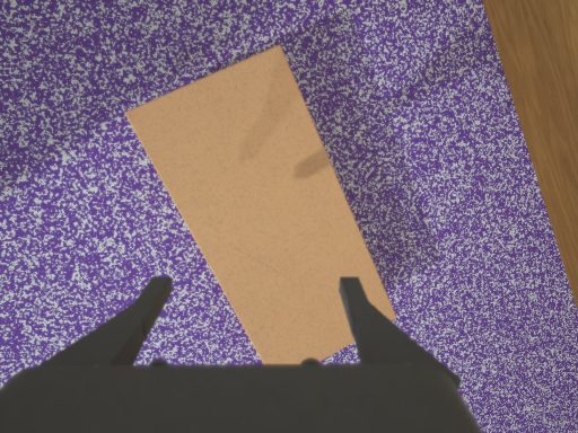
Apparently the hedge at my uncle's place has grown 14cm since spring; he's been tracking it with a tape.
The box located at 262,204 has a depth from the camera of 18.4cm.
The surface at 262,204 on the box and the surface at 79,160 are 11.1cm apart.
